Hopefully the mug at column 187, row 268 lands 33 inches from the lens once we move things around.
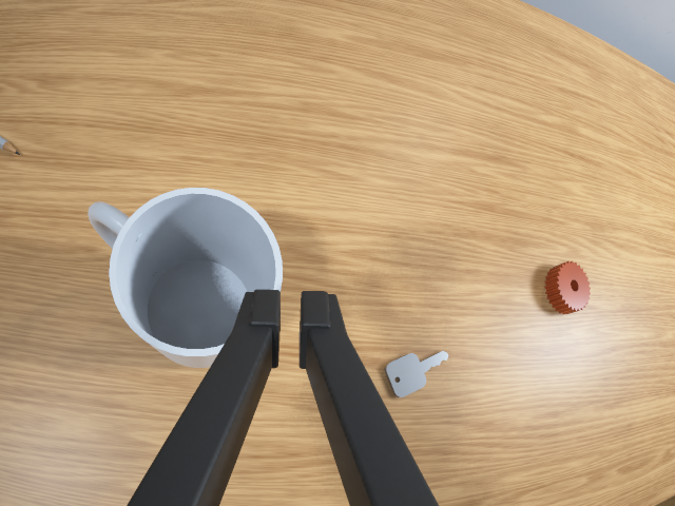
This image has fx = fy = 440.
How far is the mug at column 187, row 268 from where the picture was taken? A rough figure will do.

About 11 inches

